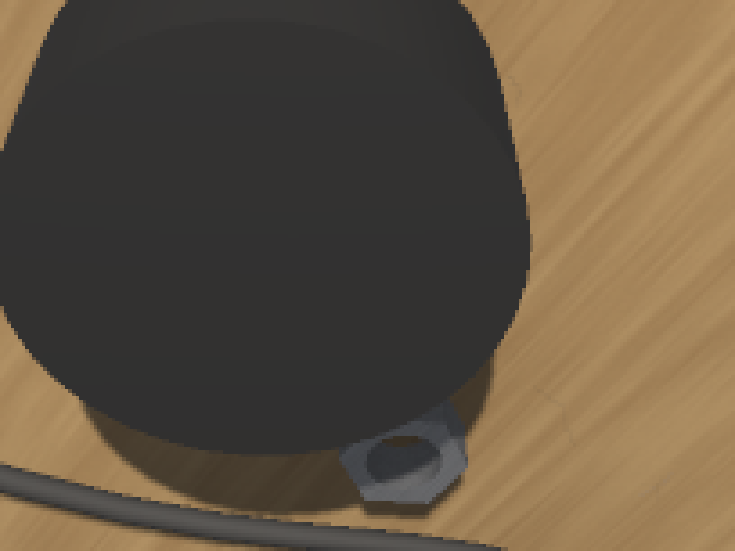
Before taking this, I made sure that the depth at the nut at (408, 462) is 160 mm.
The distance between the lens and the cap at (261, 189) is 112 mm.
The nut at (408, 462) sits 160 mm from the camera.
